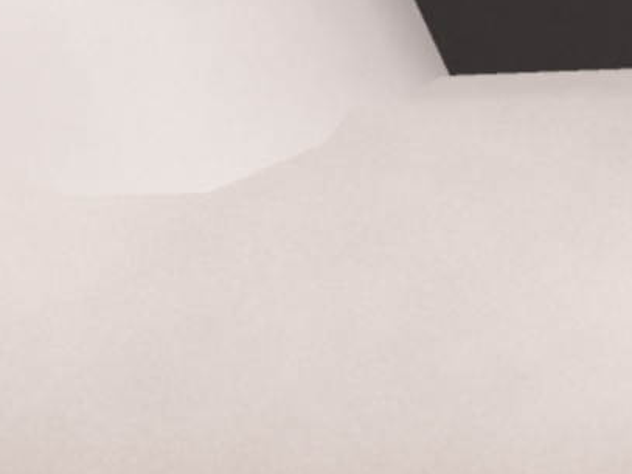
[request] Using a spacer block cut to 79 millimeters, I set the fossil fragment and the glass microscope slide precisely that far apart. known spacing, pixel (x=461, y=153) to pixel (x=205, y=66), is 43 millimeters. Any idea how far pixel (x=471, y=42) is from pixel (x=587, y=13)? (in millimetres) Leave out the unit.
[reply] 34
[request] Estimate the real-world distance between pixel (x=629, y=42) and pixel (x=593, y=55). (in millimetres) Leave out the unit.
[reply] 11
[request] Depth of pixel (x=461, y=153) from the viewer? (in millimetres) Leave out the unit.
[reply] 796
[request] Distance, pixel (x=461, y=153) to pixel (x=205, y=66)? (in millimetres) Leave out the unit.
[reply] 43
